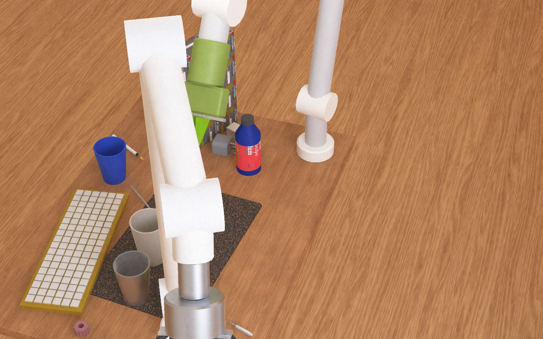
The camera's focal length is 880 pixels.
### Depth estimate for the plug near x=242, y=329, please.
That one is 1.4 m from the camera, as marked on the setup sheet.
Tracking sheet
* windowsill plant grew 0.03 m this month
1.4 m

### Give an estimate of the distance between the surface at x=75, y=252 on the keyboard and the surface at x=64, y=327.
roughly 0.15 m

